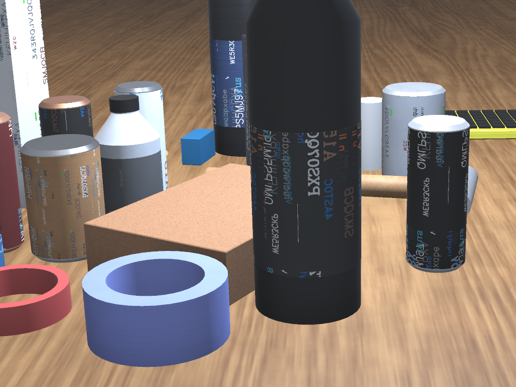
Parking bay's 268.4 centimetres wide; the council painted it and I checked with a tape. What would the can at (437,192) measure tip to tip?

close to 13.9 centimetres

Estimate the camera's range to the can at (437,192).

79.8 centimetres, roughly.

